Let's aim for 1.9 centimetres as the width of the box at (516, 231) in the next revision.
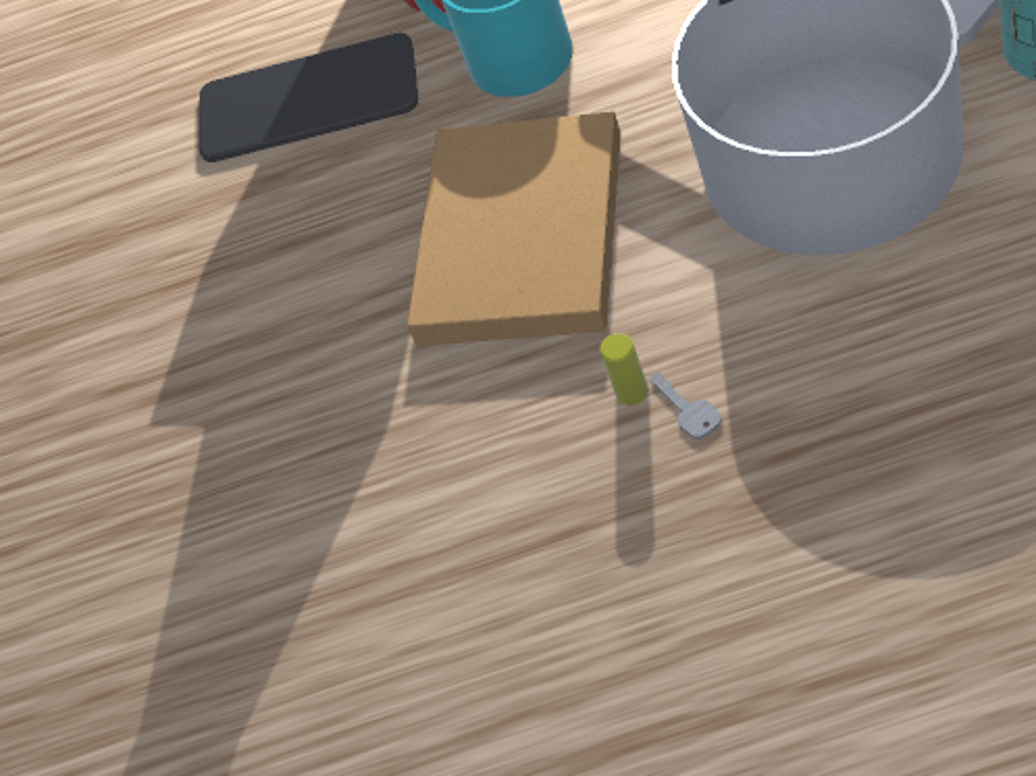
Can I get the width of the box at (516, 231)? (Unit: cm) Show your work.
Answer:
Distance from the camera ≈ 118.8 cm
Opposite edges: (423, 222), (612, 235)
Apparent size = sqrt((612 - 423)^2 + (235 - 222)^2) = 189 px
Focal length ≈ 1890 px
Real size = distance from the camera * apparent size / focal length = 118.8 * 189 / 1890 = 11.9 cm
